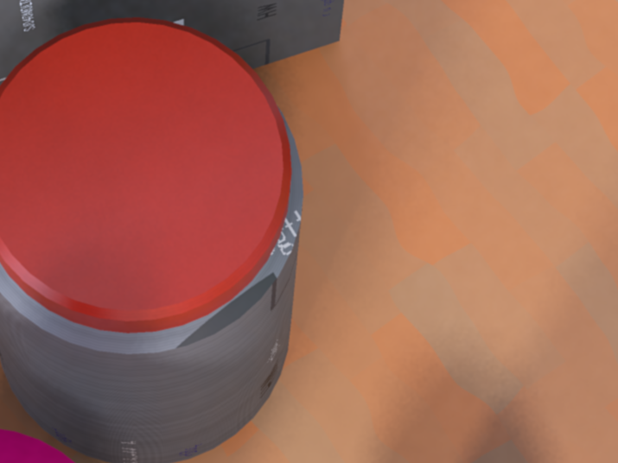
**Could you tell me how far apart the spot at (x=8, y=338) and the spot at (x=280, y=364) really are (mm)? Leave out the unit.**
94

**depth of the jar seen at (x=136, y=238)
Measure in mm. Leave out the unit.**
774

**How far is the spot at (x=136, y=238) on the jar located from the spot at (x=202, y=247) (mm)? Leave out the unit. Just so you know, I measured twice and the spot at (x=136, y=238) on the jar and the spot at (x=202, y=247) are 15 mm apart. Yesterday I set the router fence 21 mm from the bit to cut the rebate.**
15

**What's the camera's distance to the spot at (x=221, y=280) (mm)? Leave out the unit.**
756

